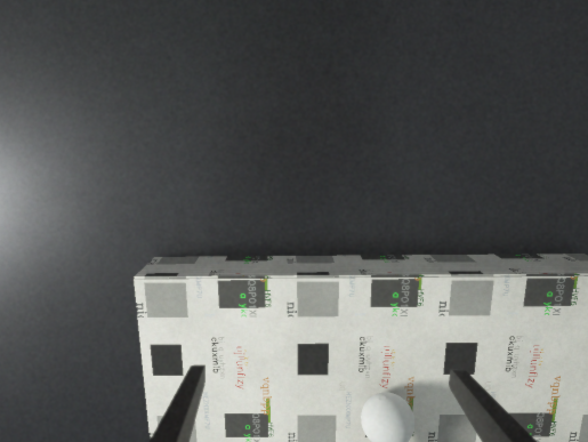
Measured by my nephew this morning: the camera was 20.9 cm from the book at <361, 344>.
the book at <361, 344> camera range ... 20.9 cm
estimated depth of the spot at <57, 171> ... 22.2 cm
